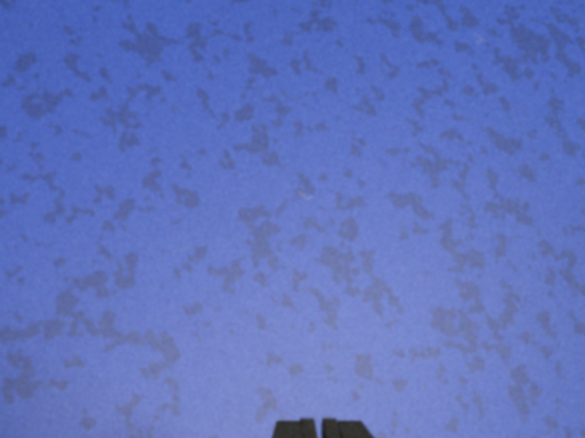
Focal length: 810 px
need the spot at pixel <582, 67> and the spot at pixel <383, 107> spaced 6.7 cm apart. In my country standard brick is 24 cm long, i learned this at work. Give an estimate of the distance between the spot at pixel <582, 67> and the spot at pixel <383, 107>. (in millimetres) 70 mm
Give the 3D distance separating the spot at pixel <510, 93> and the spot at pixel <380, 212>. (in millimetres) 60 mm
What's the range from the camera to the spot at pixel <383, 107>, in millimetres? 223 mm
